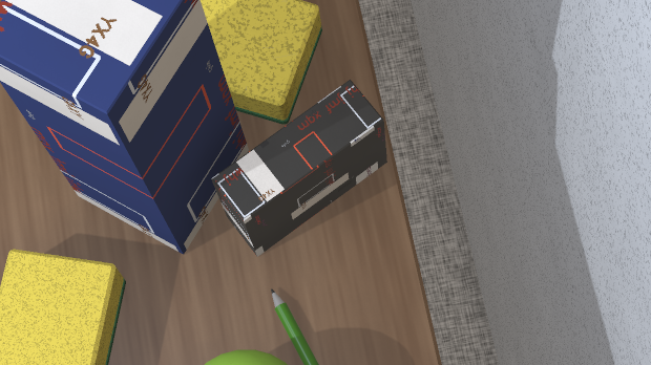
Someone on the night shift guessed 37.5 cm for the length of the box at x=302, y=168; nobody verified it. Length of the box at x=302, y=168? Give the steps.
Distance from the camera ≈ 81.6 cm
Edges: (230, 220), (377, 113)
Apparent span = √((377 − 230)² + (220 − 113)²) = 182 px
Focal length ≈ 1540 px
Actual span = distance from the camera × apparent span ÷ focal length = 81.6 × 182 ÷ 1540 = 9.6 cm
